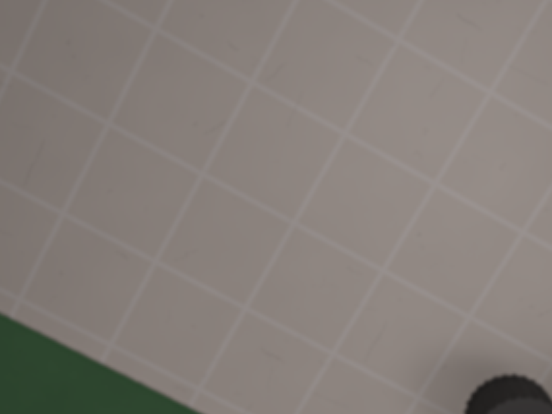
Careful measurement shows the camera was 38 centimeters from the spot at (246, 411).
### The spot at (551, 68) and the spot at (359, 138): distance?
9 centimeters

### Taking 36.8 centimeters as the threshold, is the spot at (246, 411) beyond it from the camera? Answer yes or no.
yes

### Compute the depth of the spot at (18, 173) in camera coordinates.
35.7 centimeters

